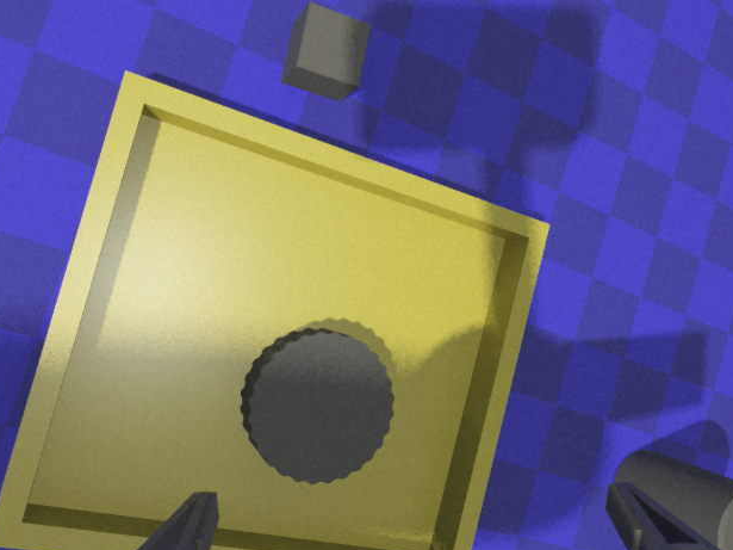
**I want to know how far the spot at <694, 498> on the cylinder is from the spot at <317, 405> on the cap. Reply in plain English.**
~14.2 cm

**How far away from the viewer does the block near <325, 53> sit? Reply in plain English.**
Estimated at 20.3 cm.

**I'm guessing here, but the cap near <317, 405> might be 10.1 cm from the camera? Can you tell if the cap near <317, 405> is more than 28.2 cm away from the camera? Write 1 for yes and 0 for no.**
0

